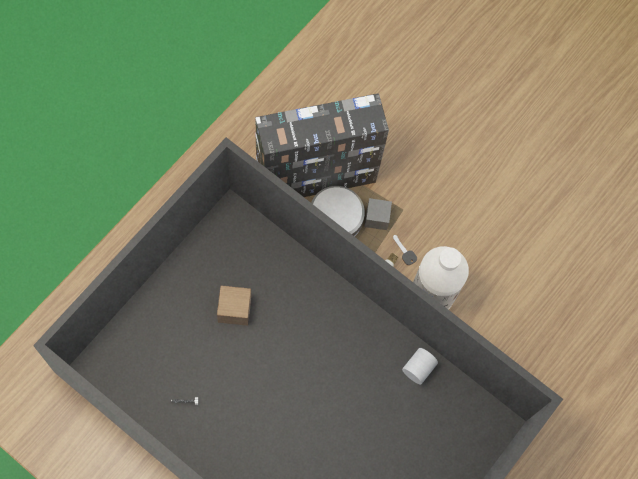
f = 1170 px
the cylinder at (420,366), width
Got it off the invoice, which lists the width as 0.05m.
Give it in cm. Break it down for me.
Actual size = 5.0 cm, as given
So the width is 5.0 cm.
